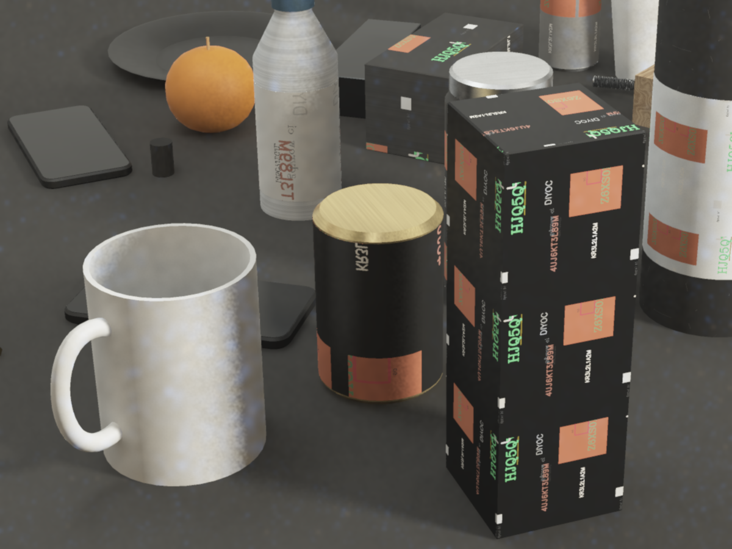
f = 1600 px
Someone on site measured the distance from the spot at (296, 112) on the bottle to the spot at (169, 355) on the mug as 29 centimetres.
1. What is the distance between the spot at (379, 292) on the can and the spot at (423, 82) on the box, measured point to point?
31.4 centimetres
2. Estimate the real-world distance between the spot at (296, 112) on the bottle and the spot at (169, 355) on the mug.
29 centimetres
